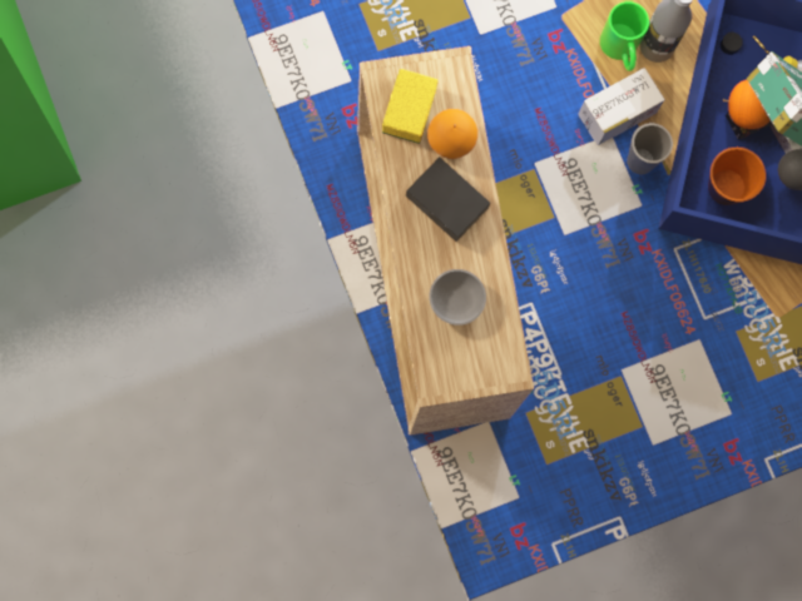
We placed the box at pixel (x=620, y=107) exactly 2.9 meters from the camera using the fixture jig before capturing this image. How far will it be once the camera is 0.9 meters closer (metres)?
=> 2
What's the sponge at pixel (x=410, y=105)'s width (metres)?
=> 0.06
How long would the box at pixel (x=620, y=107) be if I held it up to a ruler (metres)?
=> 0.14
